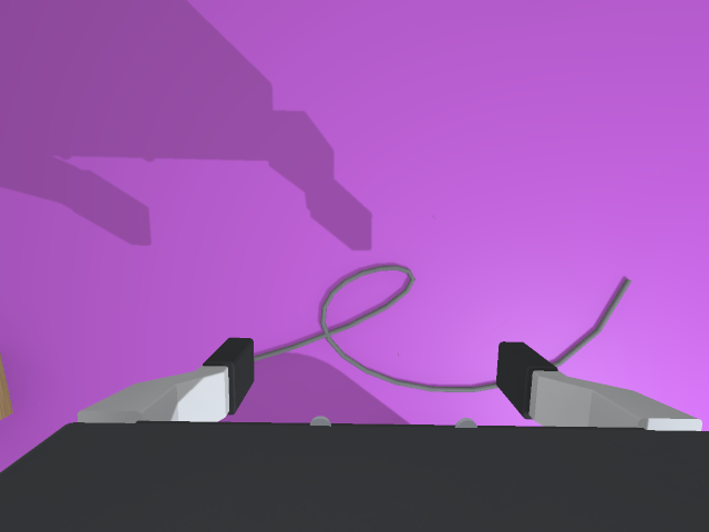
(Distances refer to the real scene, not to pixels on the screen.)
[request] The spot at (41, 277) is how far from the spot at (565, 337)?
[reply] Approx. 329mm
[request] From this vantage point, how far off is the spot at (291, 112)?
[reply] Approx. 217mm
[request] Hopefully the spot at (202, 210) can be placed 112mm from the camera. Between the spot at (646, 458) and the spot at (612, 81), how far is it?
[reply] Approx. 222mm
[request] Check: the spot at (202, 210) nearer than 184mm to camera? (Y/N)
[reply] N
